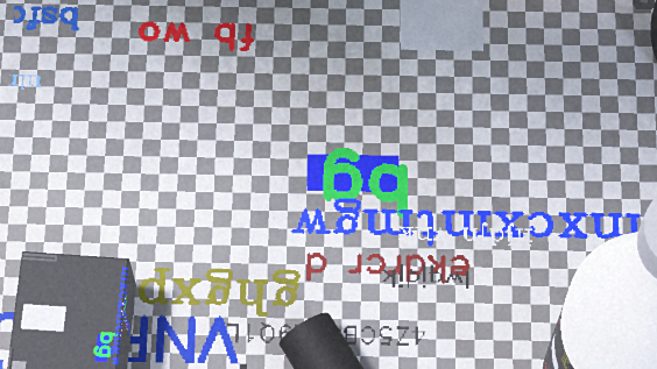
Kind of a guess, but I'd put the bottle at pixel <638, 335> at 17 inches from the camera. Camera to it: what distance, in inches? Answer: Approx. 30.3 inches
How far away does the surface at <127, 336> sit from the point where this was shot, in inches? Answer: Approx. 36.5 inches
